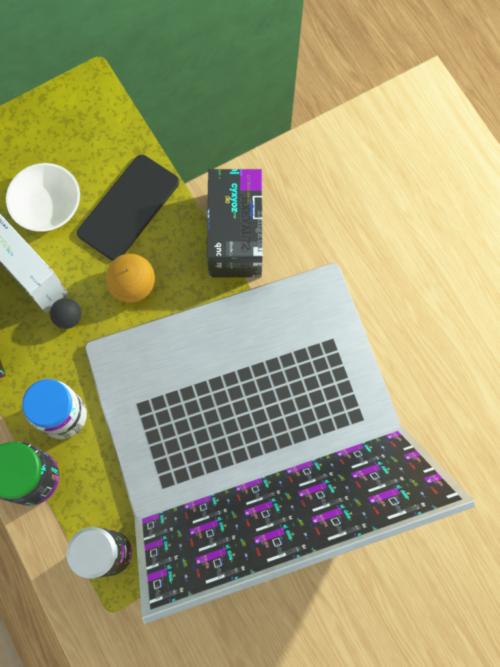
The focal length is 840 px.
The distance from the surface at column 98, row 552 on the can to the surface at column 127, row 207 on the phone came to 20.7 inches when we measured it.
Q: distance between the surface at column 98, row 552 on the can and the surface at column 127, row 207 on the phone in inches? 20.7 inches
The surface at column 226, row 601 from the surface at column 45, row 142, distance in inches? around 29.1 inches
